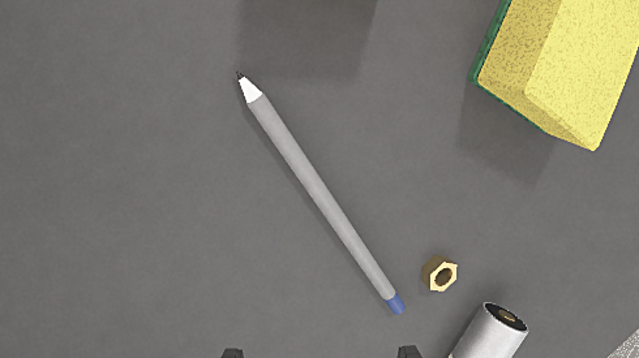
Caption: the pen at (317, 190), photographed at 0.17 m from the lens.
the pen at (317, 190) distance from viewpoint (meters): 0.17
